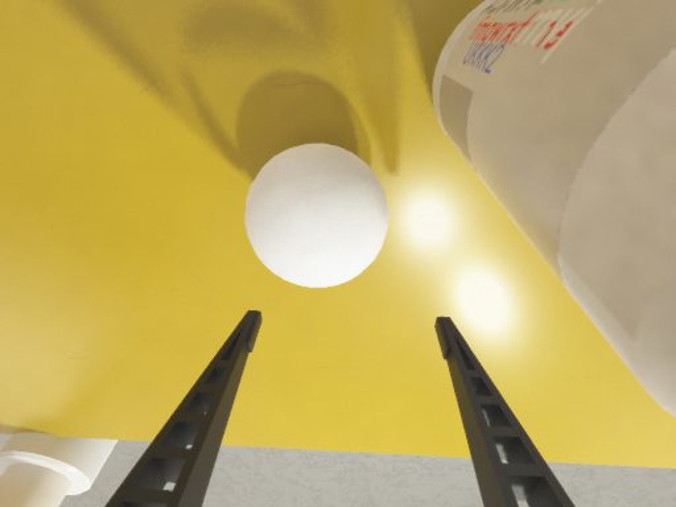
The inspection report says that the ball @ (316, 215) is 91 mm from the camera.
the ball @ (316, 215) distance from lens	91 mm
